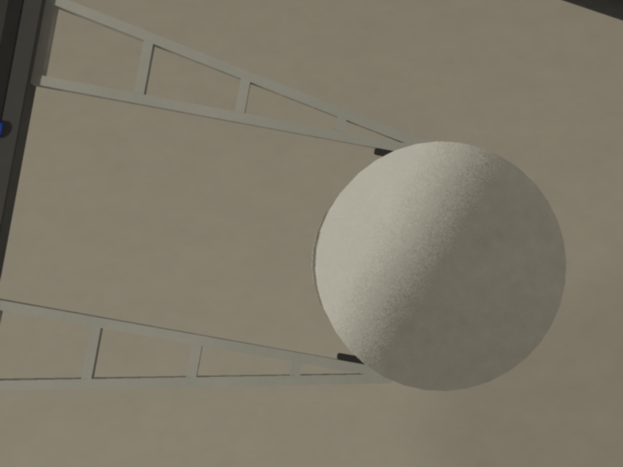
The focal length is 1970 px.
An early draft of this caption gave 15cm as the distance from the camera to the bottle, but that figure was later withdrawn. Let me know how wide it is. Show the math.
Depth: about 47.2 cm
Endpoints: (342, 340), (540, 192)
Span in the image = sqrt((540 - 342)^2 + (340 - 192)^2) = 247 px
True span = depth * span in the image / focal length = 47.2 * 247 / 1970 = 5.9 cm
